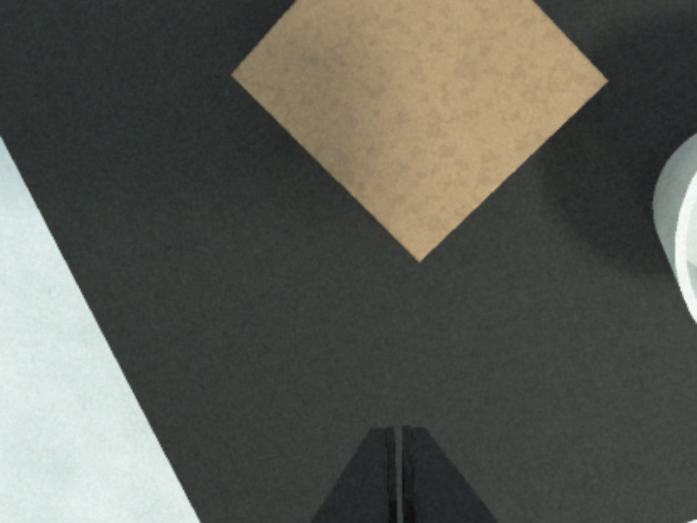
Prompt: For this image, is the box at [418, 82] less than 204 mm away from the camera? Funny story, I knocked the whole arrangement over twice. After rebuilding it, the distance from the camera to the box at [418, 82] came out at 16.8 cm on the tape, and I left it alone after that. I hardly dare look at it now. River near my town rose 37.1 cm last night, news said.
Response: Yes

